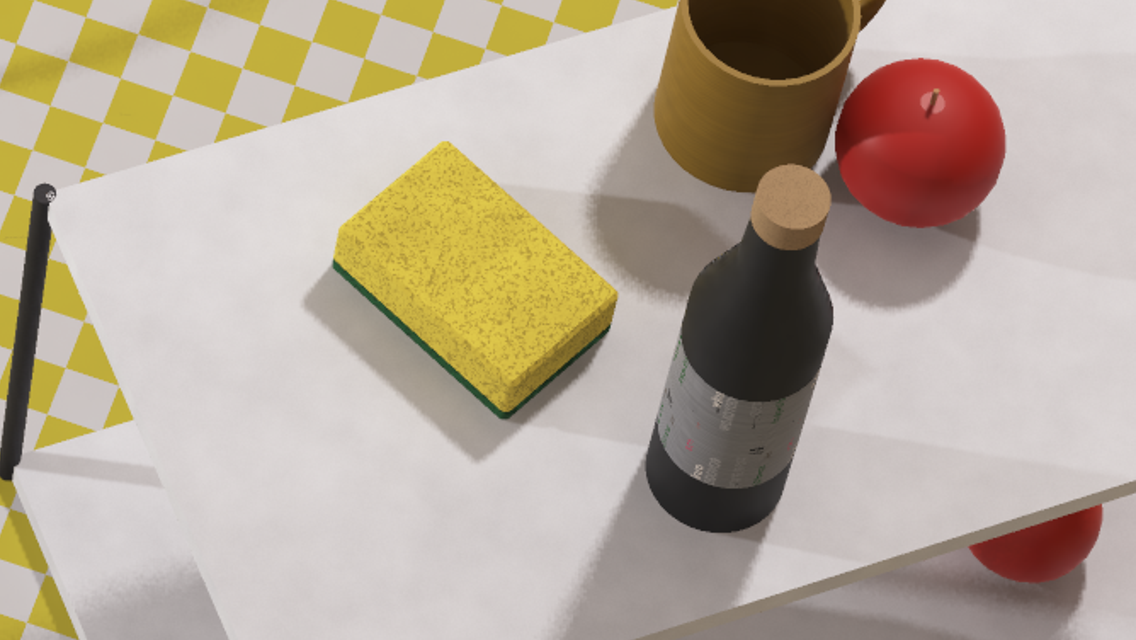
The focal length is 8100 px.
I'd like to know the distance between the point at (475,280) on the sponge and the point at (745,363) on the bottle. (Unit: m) 0.18 m
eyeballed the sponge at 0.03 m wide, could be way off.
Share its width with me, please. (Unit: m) Close to 0.07 m.
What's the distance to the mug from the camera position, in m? Around 3.55 m.
